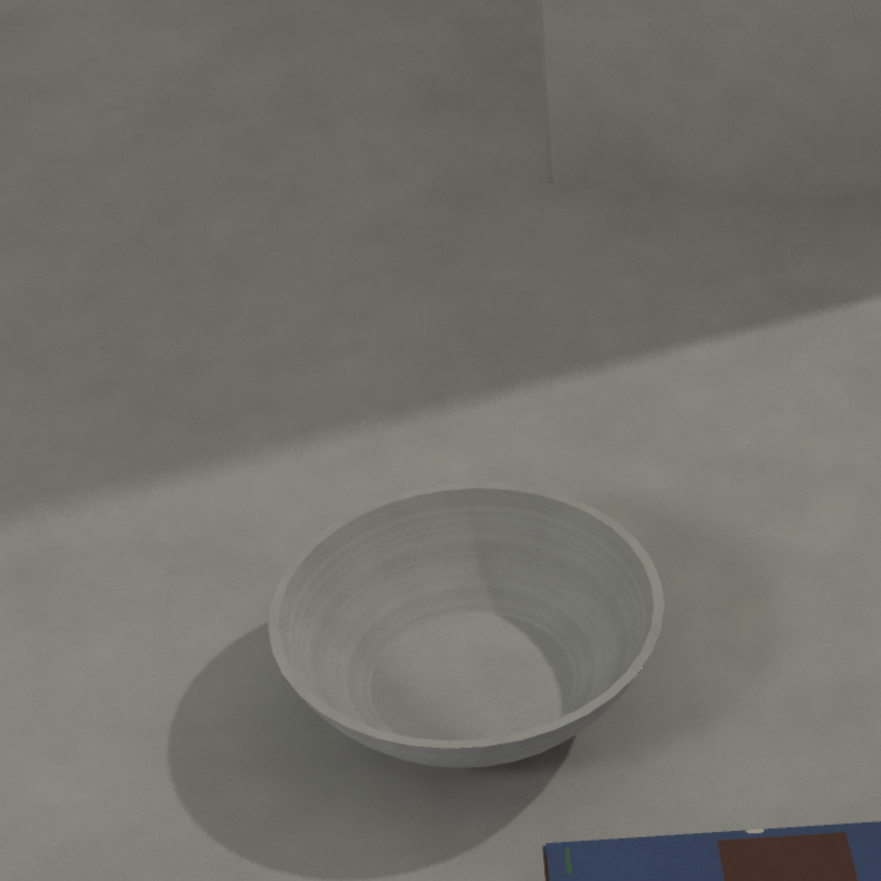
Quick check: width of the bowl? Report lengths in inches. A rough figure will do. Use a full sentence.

The physical width of the bowl comes out to 5 inches.

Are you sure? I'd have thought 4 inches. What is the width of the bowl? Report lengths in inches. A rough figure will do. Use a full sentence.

Width-wise, the bowl comes in at 5 inches.

